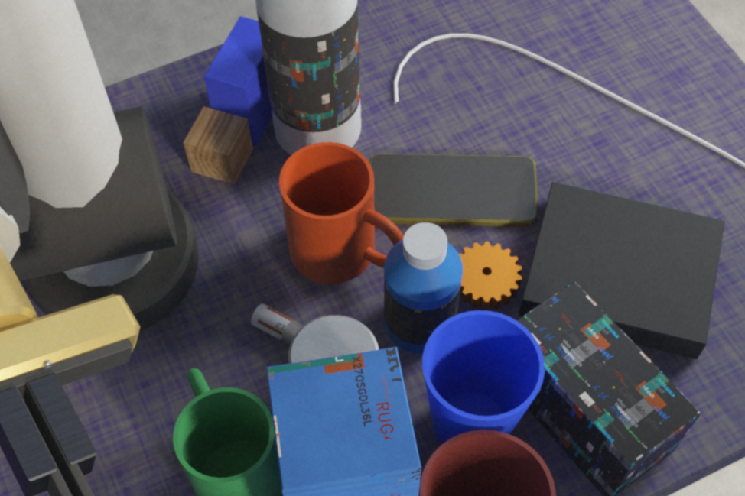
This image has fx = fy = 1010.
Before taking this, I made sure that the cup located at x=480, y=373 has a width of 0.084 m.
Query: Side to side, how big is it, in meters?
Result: 0.084 m
